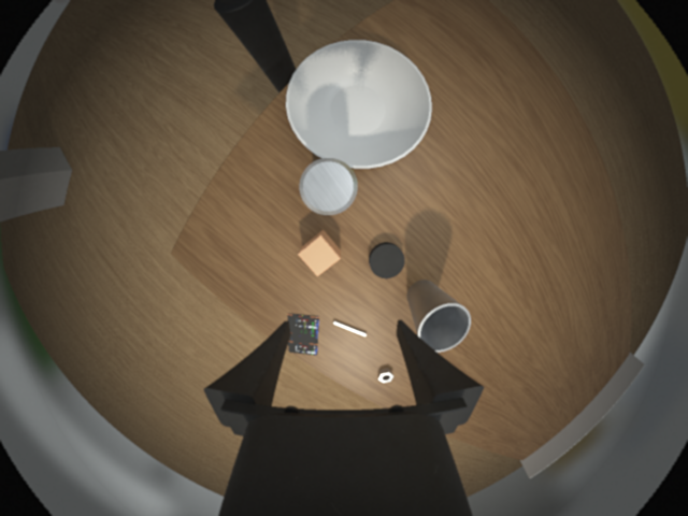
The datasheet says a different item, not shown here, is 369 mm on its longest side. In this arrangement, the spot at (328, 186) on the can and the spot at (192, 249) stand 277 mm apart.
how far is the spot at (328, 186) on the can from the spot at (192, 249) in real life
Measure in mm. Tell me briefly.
It comes to 277 mm.
